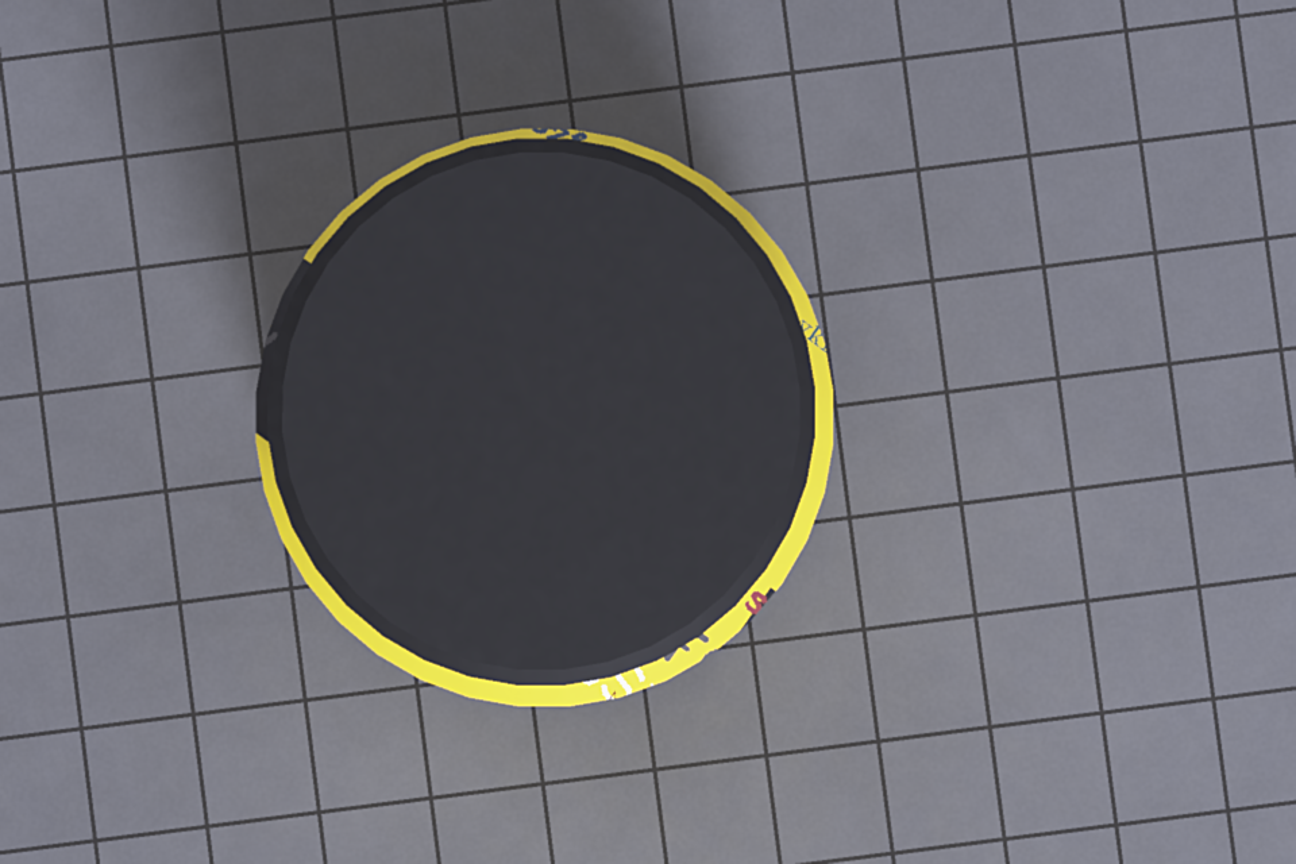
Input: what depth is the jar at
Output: 56.1 cm or so.
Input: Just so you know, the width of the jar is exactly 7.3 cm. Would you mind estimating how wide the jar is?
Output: 7.3 cm
